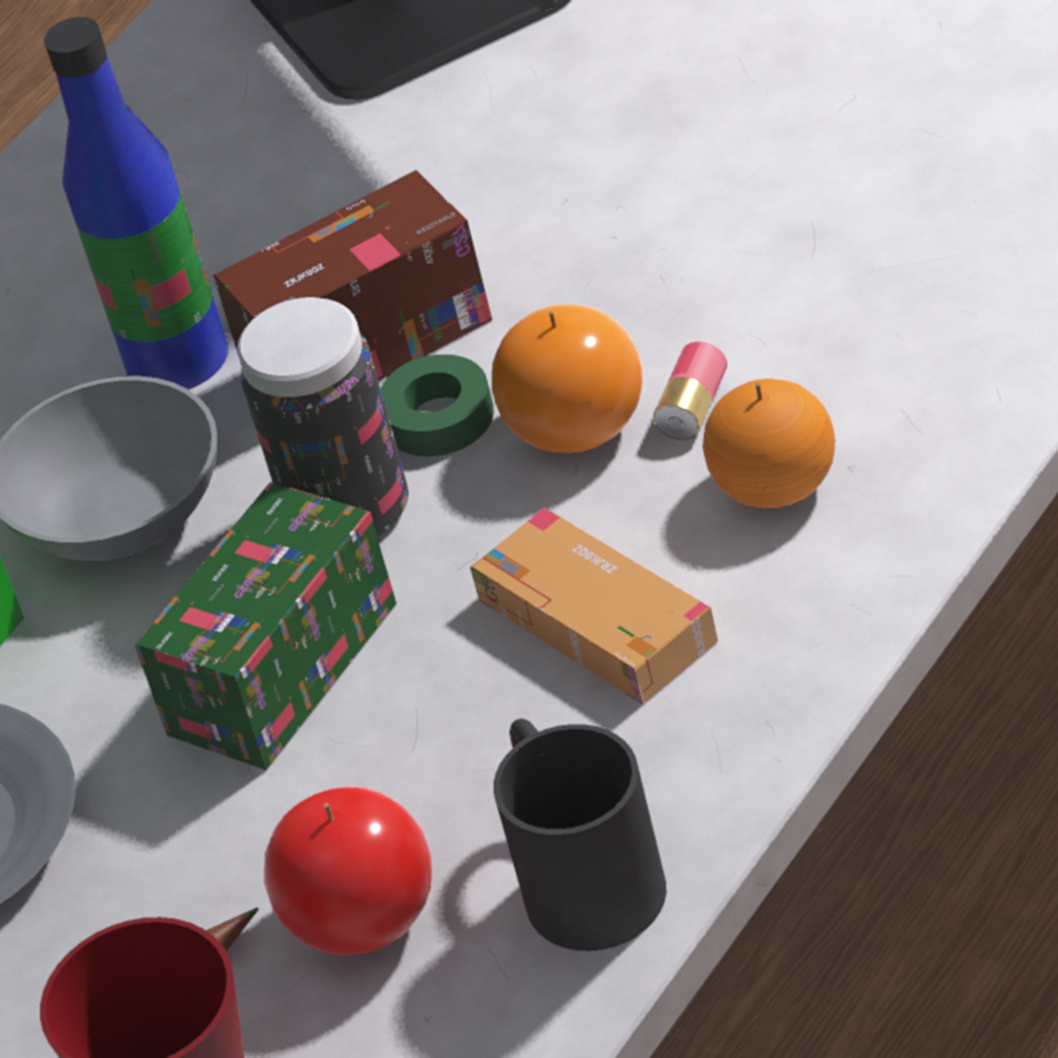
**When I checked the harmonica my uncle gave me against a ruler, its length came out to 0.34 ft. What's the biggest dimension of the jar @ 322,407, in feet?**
0.4

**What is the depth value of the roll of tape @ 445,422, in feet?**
6.9

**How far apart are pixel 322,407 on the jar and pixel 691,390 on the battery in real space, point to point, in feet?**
0.7

